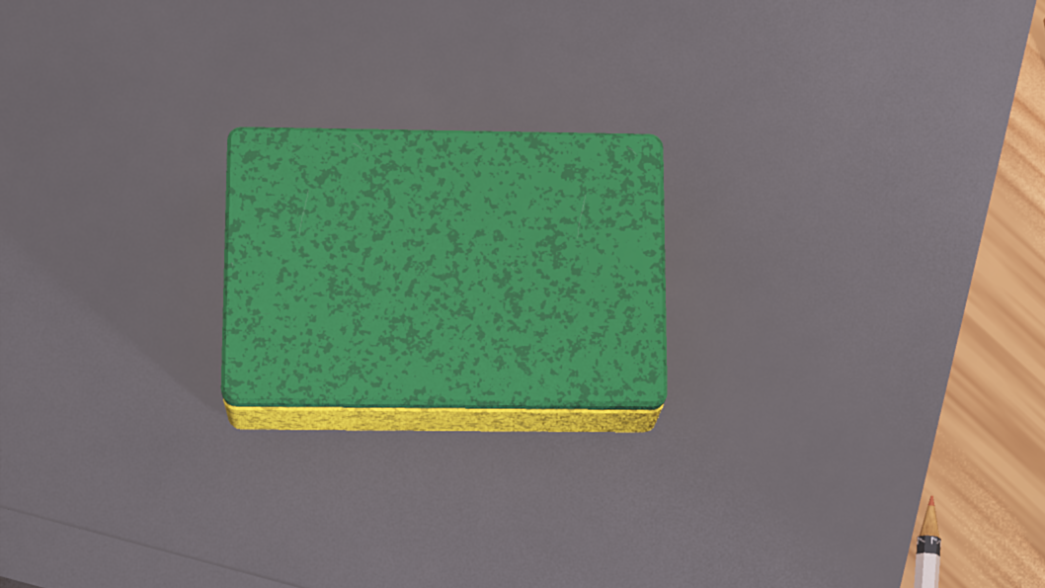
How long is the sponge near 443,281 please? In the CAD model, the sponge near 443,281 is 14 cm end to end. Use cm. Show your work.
Physical size ≈ 14.0 cm (from the question)
Answer: 14.0 cm
